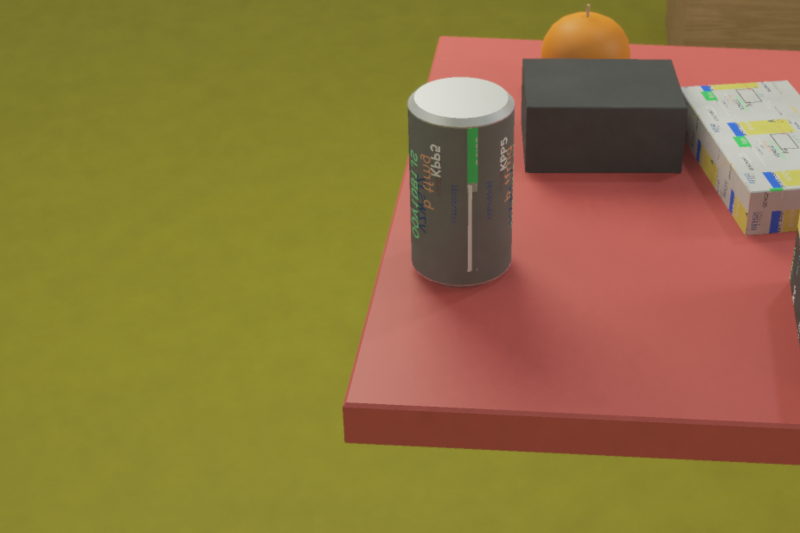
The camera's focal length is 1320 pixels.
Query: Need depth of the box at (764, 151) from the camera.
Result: ~950 millimetres
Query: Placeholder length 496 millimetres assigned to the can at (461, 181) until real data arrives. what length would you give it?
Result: ~134 millimetres
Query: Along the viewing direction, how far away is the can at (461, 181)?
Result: ~807 millimetres
